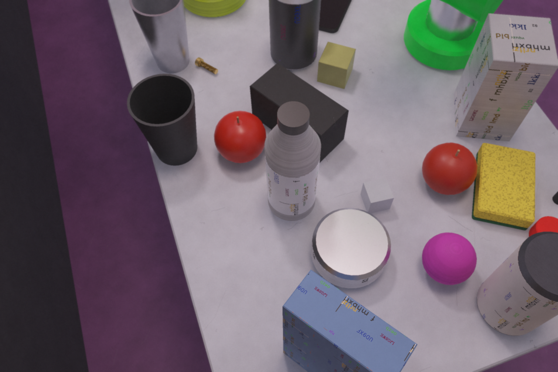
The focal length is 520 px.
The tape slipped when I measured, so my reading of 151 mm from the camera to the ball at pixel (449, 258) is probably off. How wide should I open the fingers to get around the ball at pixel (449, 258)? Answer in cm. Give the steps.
Depth ≈ 53.8 cm
Opposite edges: (430, 239), (468, 277)
Size in pixels = √((468 − 430)² + (277 − 239)²) = 54 px
True size = depth × size in pixels / focal length = 53.8 × 54 / 520 = 5.6 cm
